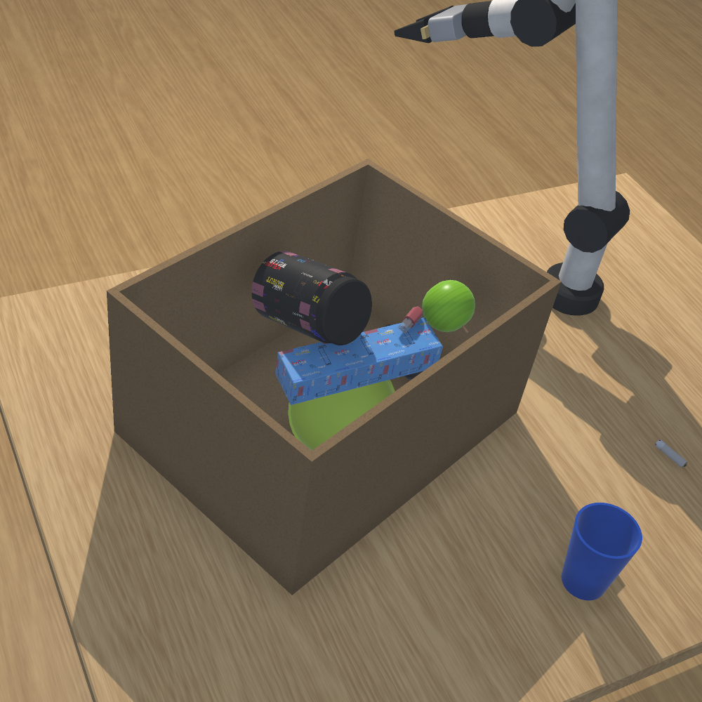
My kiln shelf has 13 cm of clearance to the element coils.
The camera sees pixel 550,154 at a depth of 327.1 cm.
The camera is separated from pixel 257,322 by 131.5 cm.
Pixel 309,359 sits 116.5 cm from the camera.
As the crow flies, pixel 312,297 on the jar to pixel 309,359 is 7.2 cm.
